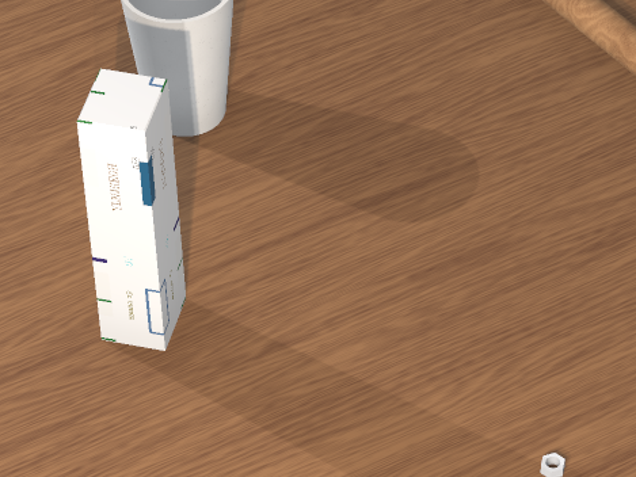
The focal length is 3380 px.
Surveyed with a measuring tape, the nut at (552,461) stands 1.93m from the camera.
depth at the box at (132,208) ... 1.92m.
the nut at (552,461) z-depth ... 1.93m.
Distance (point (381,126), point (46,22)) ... 0.24m.
